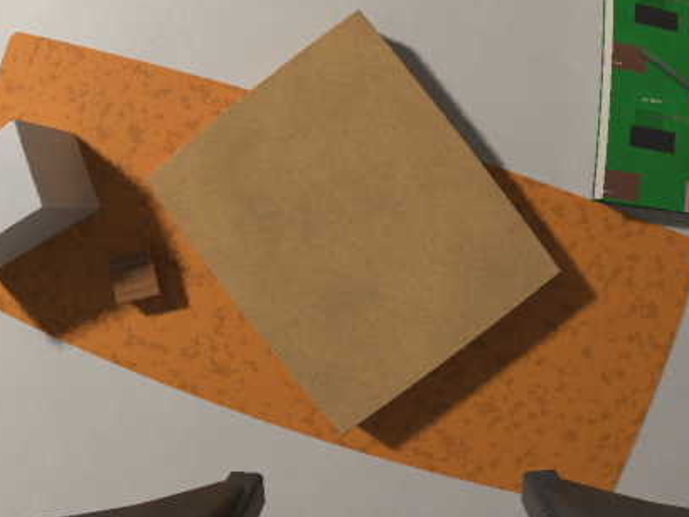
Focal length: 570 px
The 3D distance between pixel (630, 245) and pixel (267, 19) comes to 344 mm.
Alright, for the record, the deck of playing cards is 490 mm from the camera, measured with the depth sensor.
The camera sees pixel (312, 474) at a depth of 454 mm.
